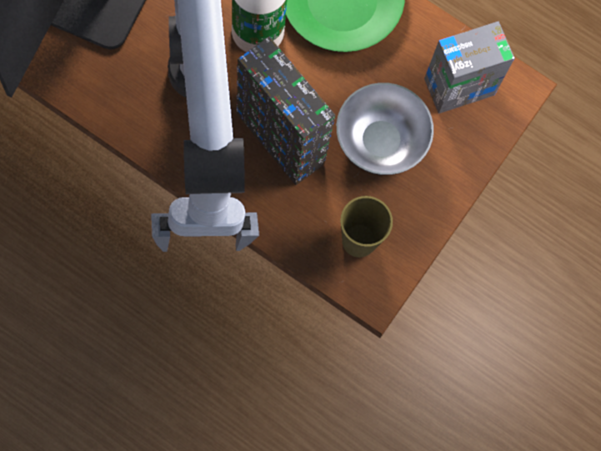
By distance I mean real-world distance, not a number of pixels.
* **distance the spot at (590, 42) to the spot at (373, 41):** 105 centimetres
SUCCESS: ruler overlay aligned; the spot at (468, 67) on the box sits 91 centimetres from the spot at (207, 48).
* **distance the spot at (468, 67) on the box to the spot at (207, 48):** 91 centimetres
